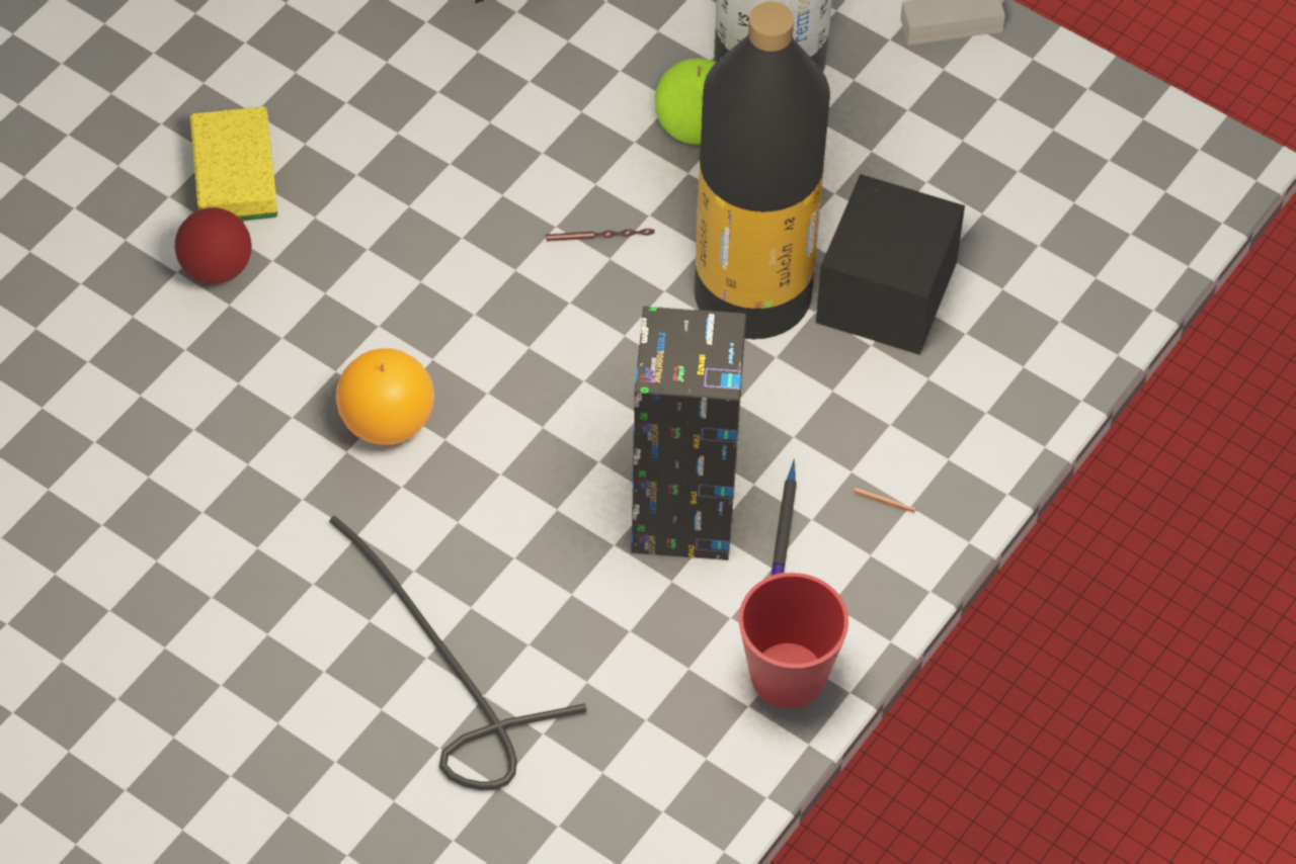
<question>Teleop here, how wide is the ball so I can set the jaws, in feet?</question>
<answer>0.2 ft</answer>
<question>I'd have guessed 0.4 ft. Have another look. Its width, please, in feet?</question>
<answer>0.2 ft</answer>
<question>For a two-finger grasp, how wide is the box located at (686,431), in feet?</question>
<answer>0.2 ft</answer>
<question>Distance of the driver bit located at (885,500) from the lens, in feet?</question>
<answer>8.1 ft</answer>
